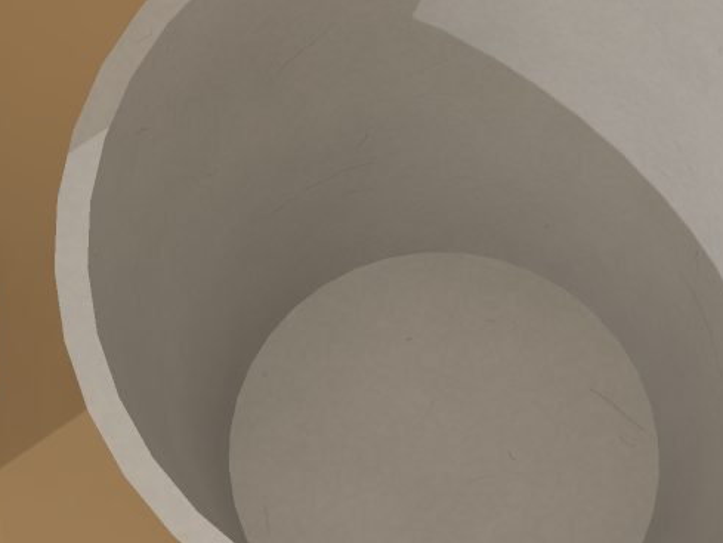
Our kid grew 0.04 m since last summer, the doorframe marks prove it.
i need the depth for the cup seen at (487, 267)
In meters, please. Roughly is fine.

Around 0.34 m.

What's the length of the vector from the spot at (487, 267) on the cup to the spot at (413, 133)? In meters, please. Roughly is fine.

I'd say 0.03 m.

